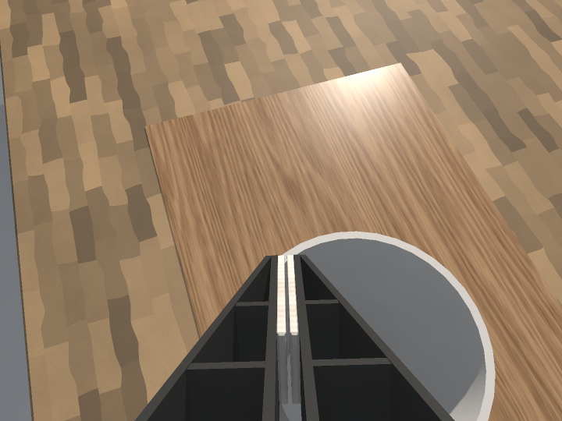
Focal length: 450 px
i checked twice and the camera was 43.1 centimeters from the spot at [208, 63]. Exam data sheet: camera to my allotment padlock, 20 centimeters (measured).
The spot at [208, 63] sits 43.1 centimeters from the camera.
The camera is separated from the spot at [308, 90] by 41.5 centimeters.
